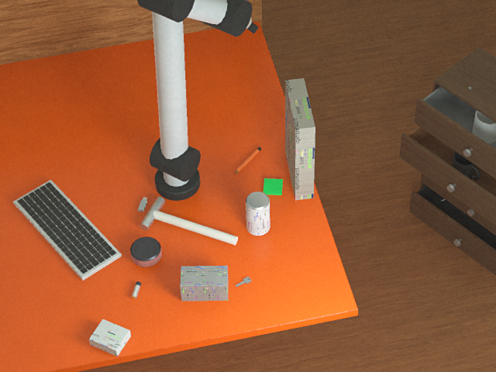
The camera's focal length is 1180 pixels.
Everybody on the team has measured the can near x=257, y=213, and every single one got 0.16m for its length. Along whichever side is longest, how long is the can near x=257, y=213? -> From what you told me, 0.16m.
